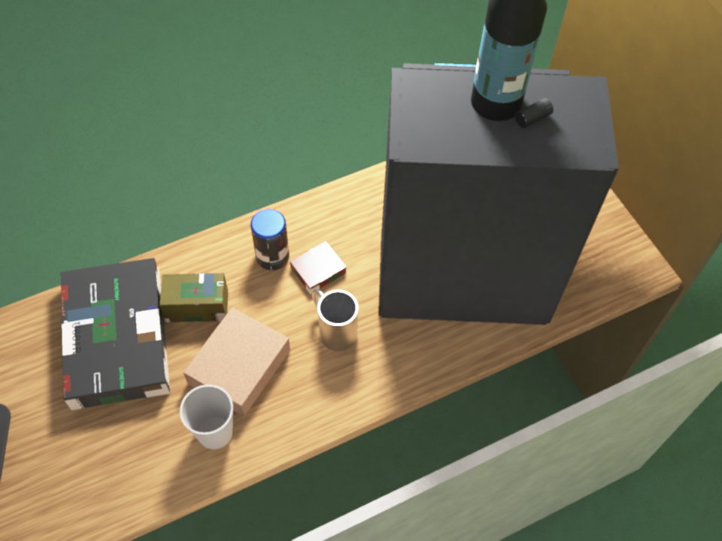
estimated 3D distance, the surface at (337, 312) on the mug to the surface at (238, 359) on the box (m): 0.21
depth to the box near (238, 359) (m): 1.54
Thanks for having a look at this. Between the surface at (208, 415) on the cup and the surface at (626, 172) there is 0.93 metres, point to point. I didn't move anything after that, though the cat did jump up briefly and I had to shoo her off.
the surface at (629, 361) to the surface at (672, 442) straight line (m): 0.39
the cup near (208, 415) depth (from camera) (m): 1.52
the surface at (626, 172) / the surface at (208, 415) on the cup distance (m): 0.93
